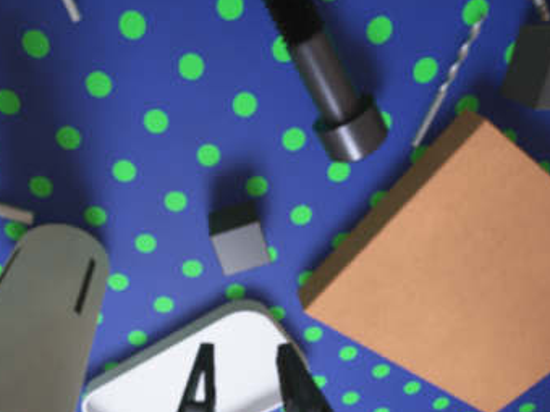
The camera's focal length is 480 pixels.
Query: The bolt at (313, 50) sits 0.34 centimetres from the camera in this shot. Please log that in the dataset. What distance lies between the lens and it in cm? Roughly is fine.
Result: 0.34 centimetres can't be right. It looks like about 21 centimetres.
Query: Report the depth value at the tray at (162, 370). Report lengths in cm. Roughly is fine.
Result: Roughly 31 centimetres.
